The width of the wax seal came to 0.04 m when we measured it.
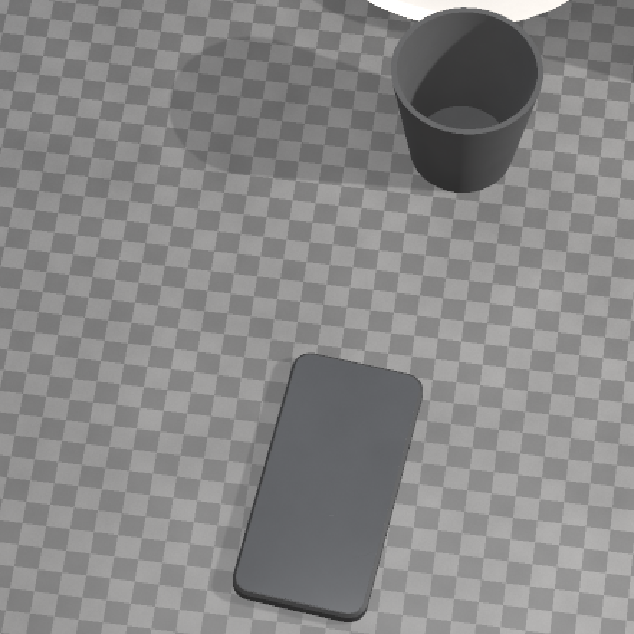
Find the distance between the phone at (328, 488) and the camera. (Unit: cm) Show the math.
Physical size ≈ 6.8 cm
Edge pixels: (263, 470), (394, 504)
Size in the image = √((394 − 263)² + (504 − 470)²) = 135 px
Focal length ≈ 3920 px
Distance = focal length × physical size / size in the image = 3920 × 6.8 / 135 = 197.5 cm
